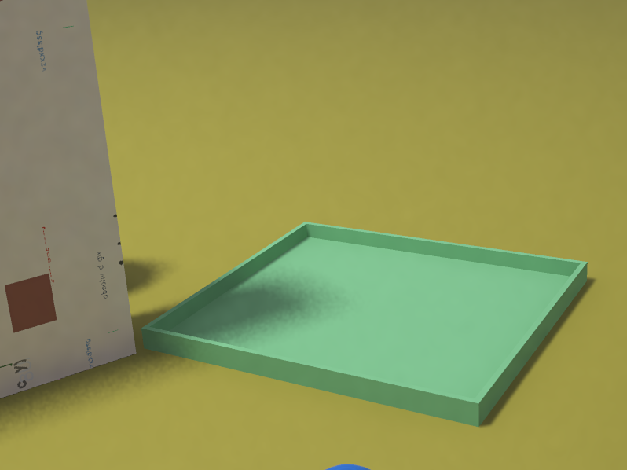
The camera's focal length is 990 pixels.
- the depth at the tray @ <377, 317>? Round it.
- ~61 cm
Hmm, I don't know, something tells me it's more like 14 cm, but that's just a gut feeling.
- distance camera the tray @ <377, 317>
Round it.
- ~61 cm
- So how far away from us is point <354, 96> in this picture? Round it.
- ~118 cm
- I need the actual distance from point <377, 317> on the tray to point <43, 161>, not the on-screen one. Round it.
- ~22 cm
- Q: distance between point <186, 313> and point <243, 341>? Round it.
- ~5 cm
